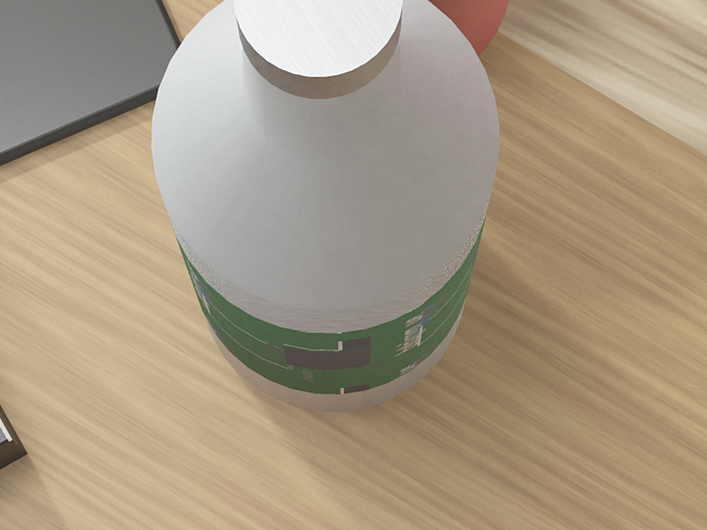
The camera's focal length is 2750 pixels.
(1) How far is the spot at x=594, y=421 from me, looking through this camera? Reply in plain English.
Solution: Looks like 775 millimeters.
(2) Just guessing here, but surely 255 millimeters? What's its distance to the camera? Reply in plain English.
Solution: Roughly 775 millimeters from the viewpoint.
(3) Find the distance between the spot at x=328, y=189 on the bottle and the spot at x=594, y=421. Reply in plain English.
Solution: roughly 240 millimeters
